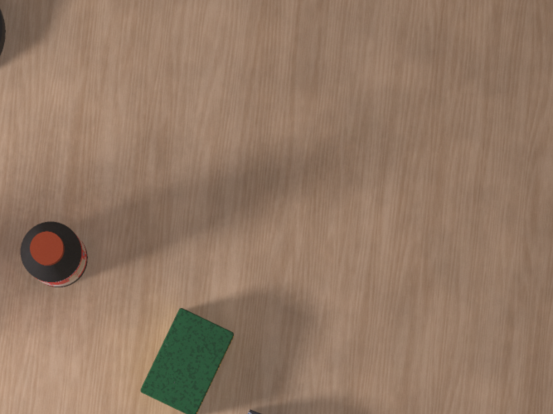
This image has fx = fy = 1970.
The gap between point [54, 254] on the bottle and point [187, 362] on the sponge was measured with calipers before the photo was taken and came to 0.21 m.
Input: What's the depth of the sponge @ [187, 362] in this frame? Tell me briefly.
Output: 2.21 m.
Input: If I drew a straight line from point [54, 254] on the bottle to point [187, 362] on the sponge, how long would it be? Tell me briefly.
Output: 0.21 m
